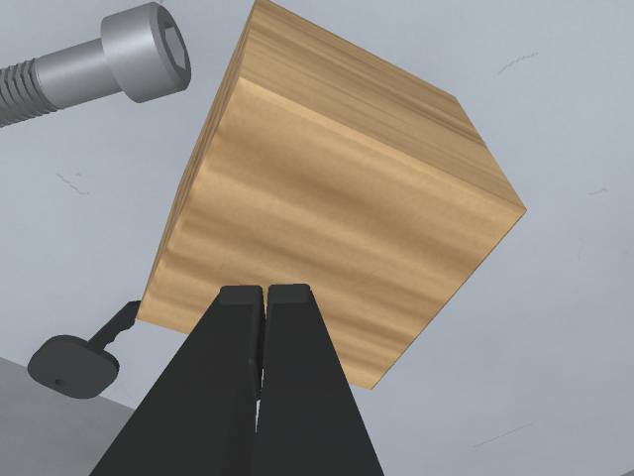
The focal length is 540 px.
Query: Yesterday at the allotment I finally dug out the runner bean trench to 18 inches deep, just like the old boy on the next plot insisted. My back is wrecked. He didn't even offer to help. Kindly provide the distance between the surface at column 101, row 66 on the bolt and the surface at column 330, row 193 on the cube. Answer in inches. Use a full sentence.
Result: As the crow flies, the surface at column 101, row 66 on the bolt to the surface at column 330, row 193 on the cube is 2.4 inches.
